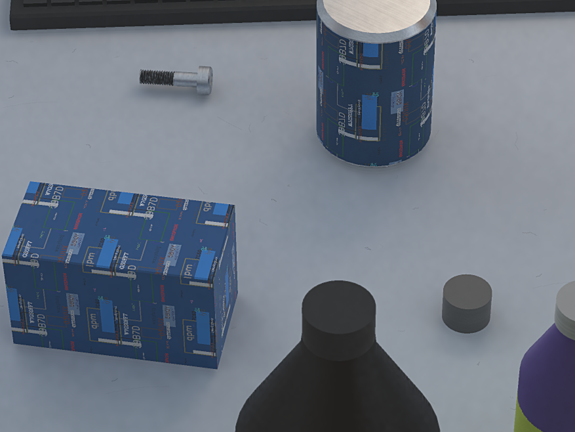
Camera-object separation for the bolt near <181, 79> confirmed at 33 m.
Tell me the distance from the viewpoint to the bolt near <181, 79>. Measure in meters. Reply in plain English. Roughly 1.46 m. The 33 m figure must have the wrong number or unit.
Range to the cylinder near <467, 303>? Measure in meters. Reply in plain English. Looks like 1.3 m.
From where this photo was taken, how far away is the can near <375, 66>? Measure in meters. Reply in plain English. Somewhere near 1.35 m.
